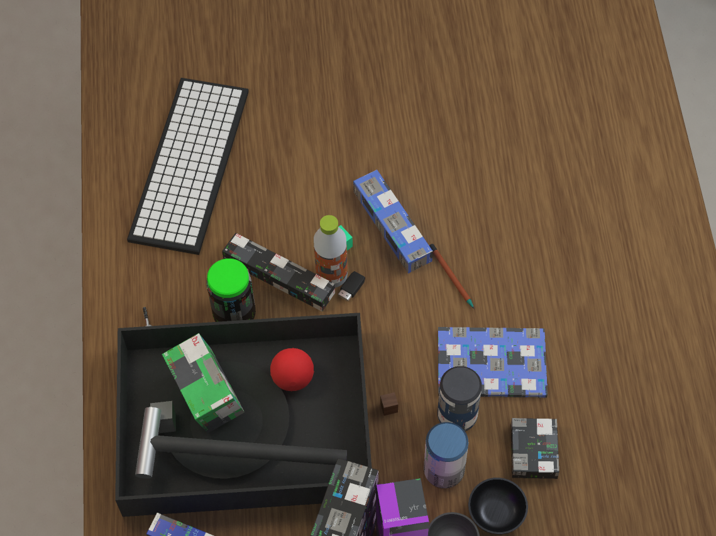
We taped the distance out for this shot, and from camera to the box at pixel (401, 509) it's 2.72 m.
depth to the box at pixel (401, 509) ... 2.72 m
